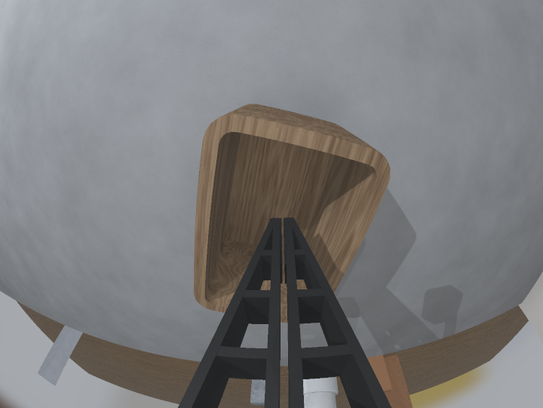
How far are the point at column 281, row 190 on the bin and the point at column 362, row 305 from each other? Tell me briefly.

Straight line: 16.4 cm.

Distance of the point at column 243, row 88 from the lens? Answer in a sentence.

I'd estimate 13.2 cm.

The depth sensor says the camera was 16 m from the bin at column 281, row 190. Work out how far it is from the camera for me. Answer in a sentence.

I think there's been a mix-up: it looks like 16.1 cm, not 16 m.

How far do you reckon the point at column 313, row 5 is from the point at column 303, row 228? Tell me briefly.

About 15.6 cm, straight-line.

